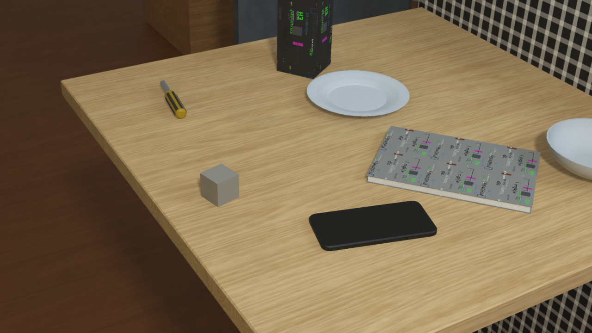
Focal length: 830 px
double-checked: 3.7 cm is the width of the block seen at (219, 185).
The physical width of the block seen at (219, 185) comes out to 3.7 cm.
